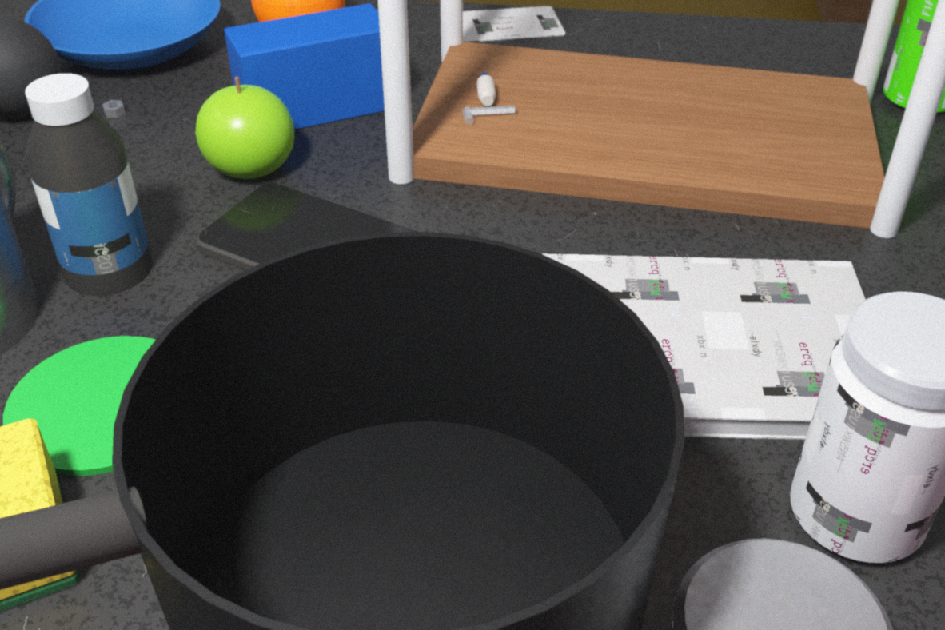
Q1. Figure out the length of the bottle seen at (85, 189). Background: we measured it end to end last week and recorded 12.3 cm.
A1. 12.3 cm

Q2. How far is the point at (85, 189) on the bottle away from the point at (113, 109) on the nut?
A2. Approx. 21 cm

